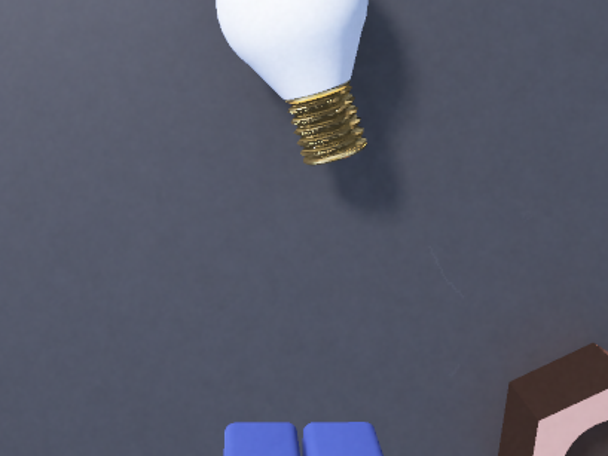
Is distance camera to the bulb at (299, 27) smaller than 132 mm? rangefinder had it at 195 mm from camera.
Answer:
no
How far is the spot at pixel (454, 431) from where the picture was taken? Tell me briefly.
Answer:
Measured from the camera, the spot at pixel (454, 431) is 267 mm away.
